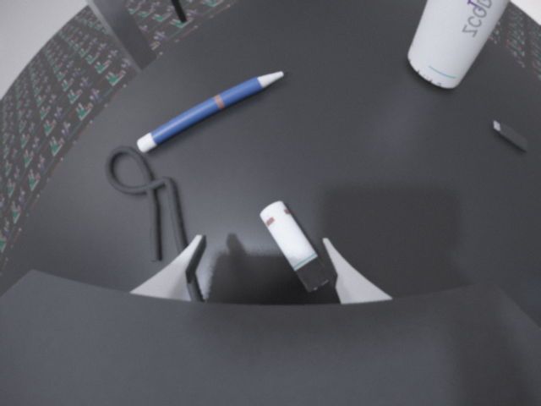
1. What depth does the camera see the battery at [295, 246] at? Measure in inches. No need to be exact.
5in.
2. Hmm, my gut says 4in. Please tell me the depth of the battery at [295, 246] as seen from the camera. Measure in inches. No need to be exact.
5in.
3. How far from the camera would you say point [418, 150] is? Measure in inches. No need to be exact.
6in.
